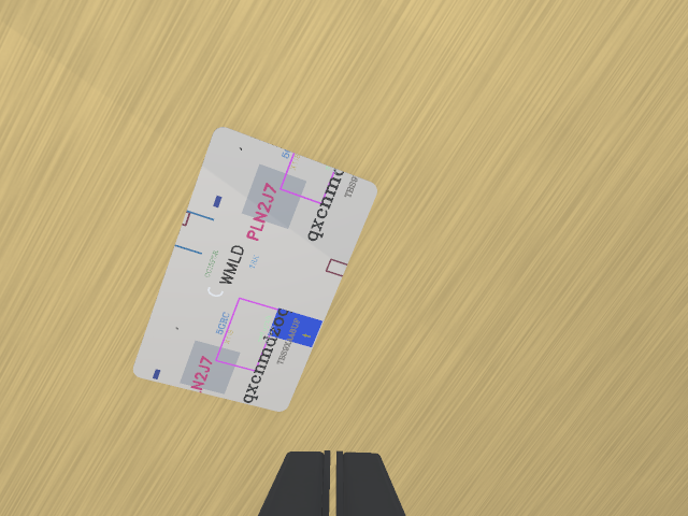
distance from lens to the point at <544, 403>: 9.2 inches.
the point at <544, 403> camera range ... 9.2 inches.
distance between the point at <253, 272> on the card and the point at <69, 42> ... 3.3 inches.
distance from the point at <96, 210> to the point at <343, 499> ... 4.8 inches.
